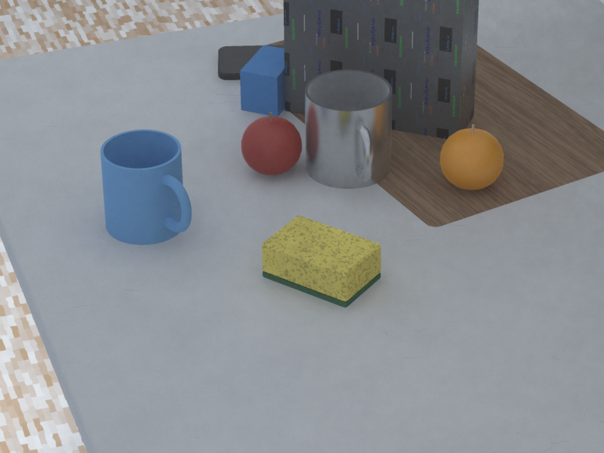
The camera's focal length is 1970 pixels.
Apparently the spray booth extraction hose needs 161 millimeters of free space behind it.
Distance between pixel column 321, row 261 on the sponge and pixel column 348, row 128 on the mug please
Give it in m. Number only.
0.2
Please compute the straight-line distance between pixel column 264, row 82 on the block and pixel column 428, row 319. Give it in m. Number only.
0.42
